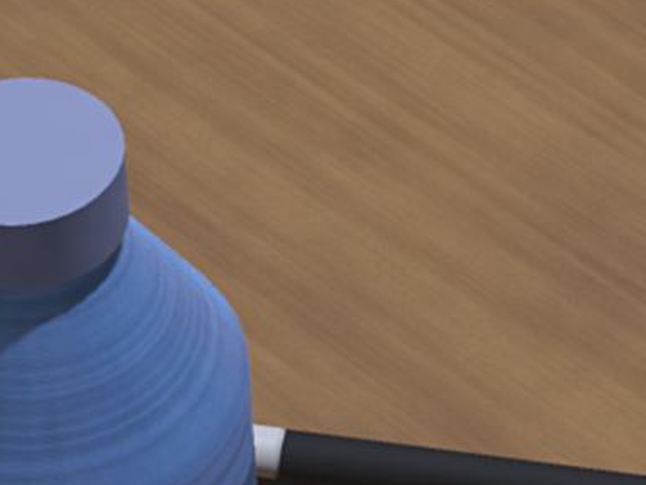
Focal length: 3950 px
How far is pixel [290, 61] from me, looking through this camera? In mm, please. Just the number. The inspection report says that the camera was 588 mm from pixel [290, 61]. 588
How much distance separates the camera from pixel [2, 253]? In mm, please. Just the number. 408
